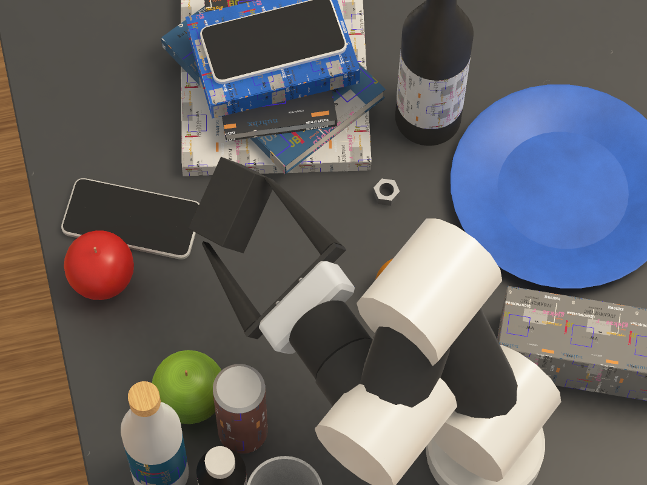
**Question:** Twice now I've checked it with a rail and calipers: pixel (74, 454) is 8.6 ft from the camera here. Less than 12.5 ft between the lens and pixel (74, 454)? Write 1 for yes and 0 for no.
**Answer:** 1

